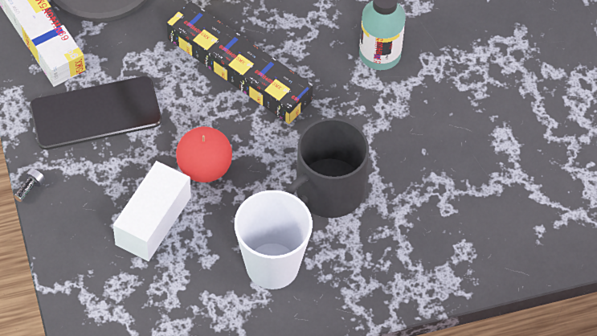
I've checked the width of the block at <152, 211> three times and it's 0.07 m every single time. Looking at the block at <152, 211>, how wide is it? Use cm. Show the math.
Real size ≈ 7.0 cm, as given
Answer: 7.0 cm
